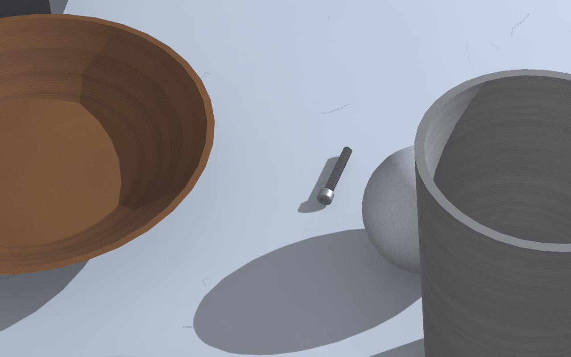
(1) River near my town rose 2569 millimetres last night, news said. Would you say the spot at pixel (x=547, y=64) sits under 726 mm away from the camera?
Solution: yes
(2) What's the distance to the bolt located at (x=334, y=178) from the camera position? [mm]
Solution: 539 mm
